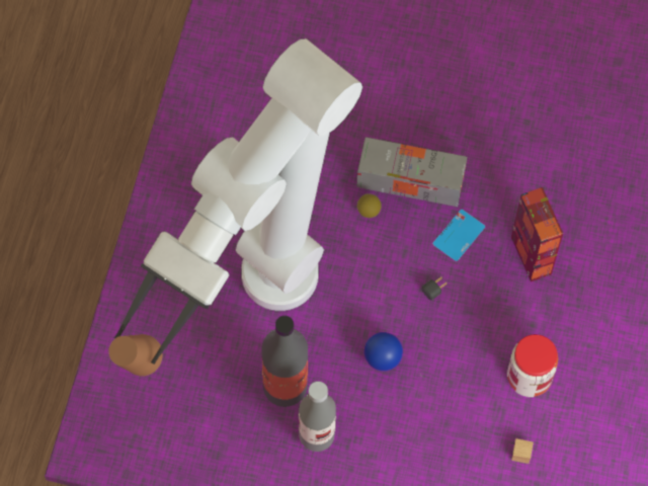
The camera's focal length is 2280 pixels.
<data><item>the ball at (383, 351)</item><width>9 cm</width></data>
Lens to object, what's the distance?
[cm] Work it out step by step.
Actual span ≈ 9.0 cm (your figure)
Opposite edges: (365, 351), (402, 351)
Apparent span = 402 - 365 = 37 px
Distance from the camera = focal length · actual span / apparent span = 2280 · 9.0 / 37 = 554.6 cm
